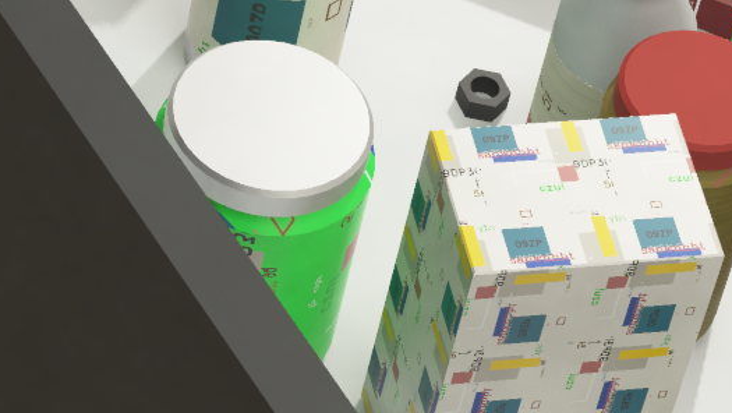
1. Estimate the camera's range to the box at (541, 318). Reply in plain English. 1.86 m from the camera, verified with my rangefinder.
That's 1.86 m.
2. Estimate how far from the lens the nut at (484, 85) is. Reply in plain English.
The camera is 2.1 m from the nut at (484, 85).
